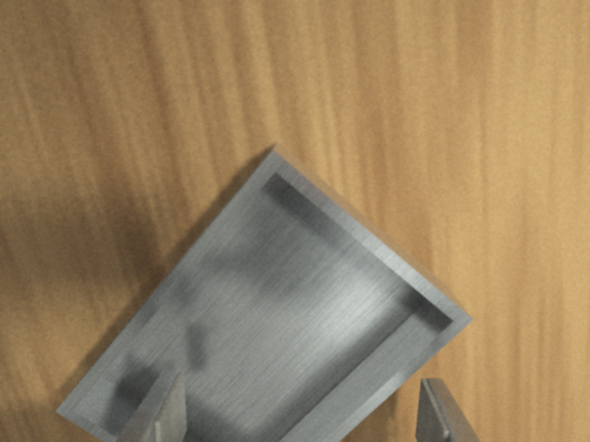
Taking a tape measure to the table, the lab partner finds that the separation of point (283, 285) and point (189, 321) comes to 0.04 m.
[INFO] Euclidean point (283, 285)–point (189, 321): 0.04 m
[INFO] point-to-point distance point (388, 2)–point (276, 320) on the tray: 0.12 m
